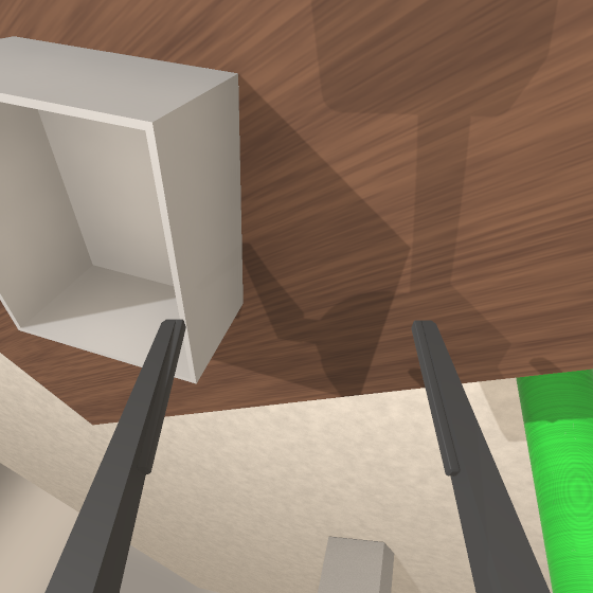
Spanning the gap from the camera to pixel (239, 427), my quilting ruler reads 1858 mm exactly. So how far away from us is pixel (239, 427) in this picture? 1858 mm
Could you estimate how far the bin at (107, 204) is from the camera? 177 mm
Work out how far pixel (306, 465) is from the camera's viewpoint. 1921 mm
